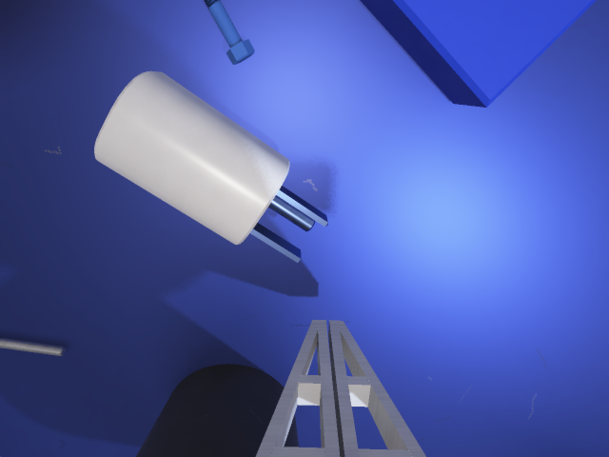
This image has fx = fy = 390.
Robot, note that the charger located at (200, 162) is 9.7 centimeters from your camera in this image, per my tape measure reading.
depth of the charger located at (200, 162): 9.7 centimeters
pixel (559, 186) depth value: 13.4 centimeters
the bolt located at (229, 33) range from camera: 11 centimeters
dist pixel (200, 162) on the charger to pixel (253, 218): 2 centimeters
